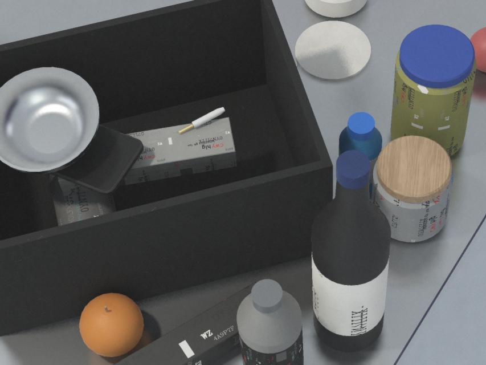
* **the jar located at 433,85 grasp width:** 8.6 cm
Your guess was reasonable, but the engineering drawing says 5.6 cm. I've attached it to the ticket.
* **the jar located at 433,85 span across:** 5.6 cm
